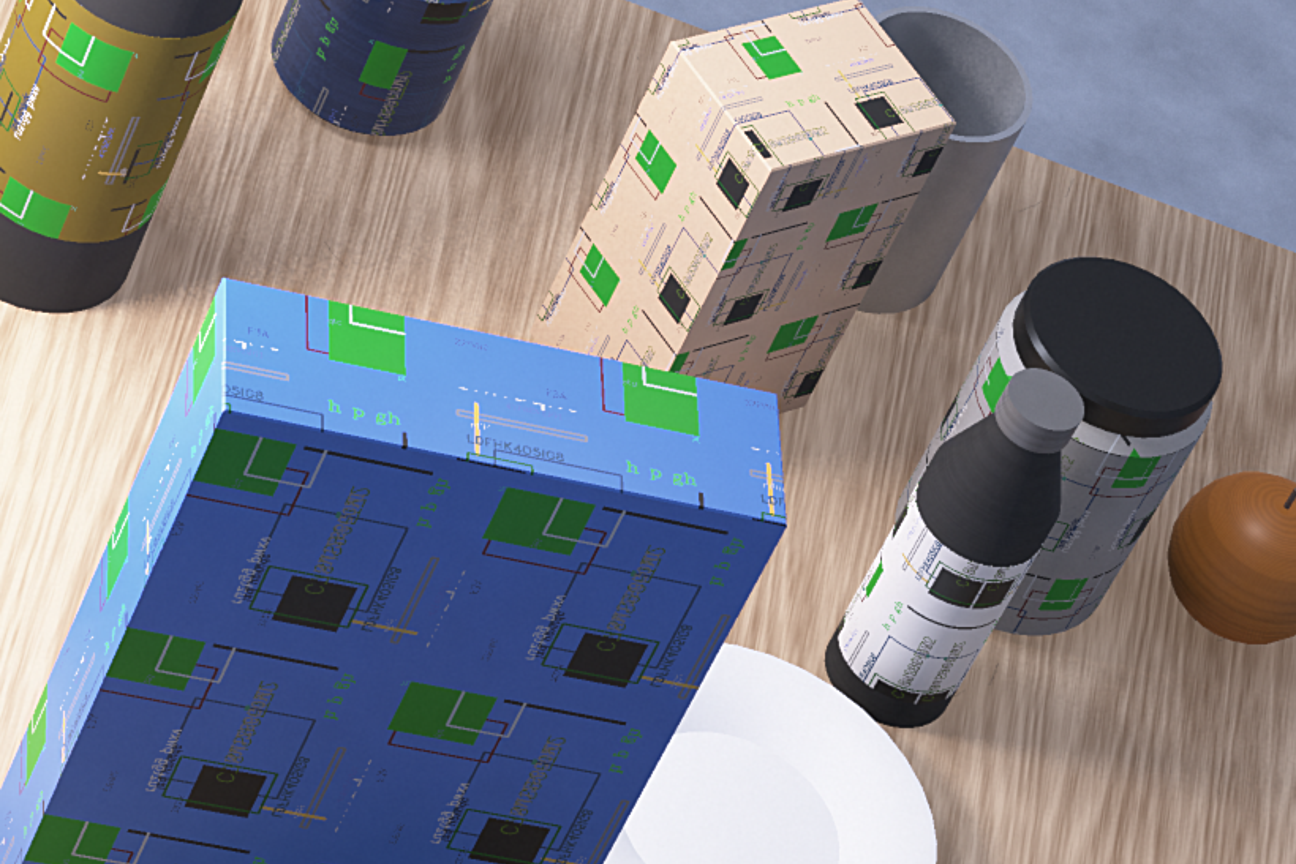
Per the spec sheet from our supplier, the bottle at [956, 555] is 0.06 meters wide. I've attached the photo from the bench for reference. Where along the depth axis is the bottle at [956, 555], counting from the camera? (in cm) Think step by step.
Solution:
Physical size ≈ 6.0 cm, as given
Endpoints: (903, 511), (1022, 580)
Size in the image = √((1022 − 903)² + (580 − 511)²) = 138 px
Focal length ≈ 6400 px
Distance = focal length × physical size / size in the image = 6400 × 6.0 / 138 = 278.3 cm
